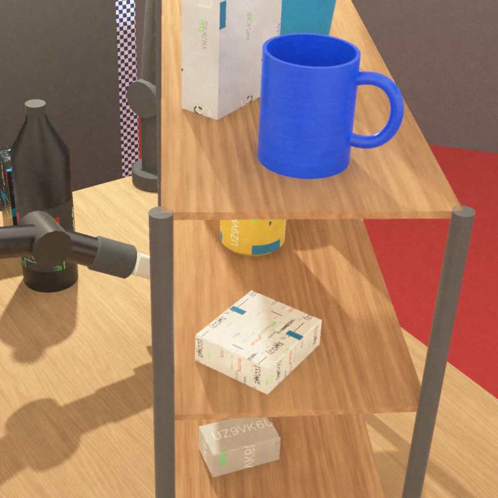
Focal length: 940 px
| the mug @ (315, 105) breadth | 10.6 cm |
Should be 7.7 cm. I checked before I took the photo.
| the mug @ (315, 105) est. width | 7.7 cm |
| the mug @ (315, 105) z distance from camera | 48.6 cm |
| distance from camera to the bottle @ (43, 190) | 102.7 cm |
